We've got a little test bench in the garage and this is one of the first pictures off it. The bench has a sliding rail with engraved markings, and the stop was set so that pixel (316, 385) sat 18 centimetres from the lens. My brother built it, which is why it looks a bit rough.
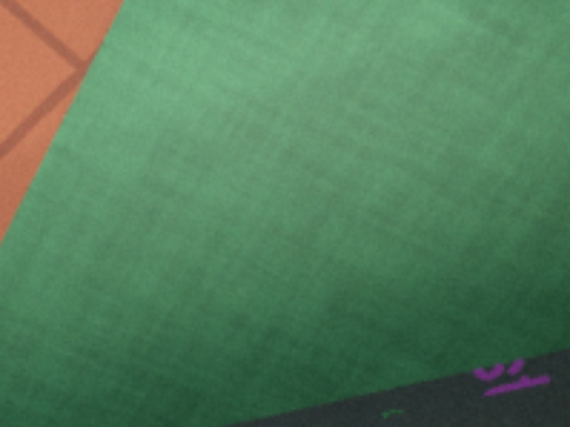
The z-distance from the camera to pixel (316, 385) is 18 centimetres.
